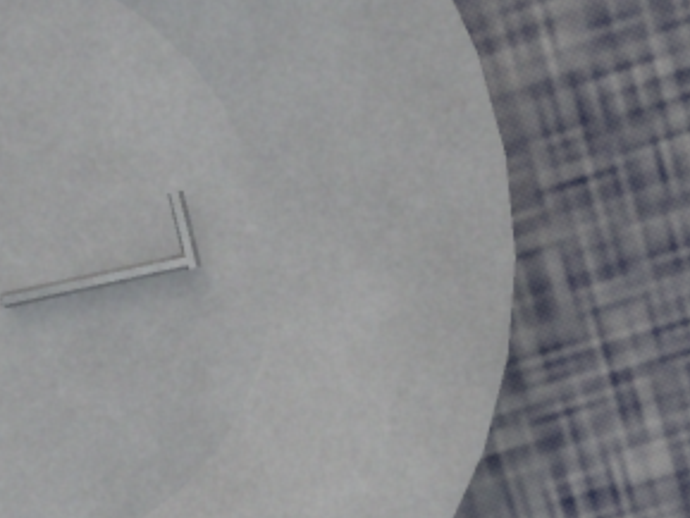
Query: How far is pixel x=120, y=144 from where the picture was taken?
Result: 20.1 cm
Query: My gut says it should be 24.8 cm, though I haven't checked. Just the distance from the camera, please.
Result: 20.1 cm
